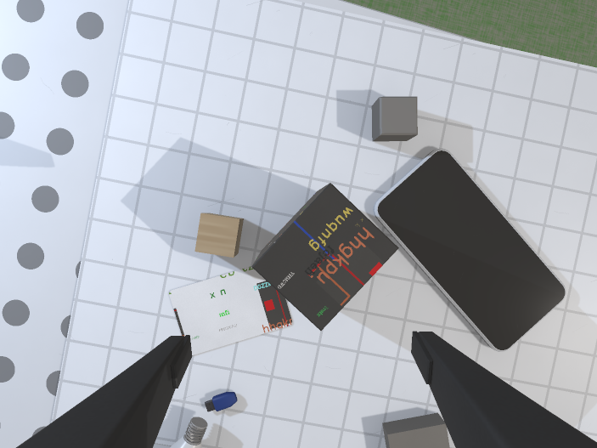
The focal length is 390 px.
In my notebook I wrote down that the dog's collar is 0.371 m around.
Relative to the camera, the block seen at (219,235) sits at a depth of 0.28 m.
